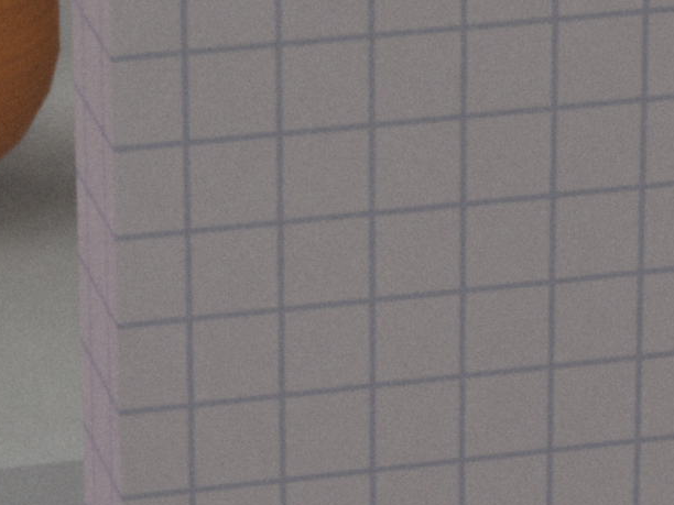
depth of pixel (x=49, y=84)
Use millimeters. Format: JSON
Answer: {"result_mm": 1042}
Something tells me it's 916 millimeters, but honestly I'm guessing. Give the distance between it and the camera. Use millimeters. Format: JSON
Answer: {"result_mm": 1042}
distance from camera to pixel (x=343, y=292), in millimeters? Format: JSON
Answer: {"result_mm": 508}
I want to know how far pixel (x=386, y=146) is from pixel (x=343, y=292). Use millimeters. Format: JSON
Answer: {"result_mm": 16}
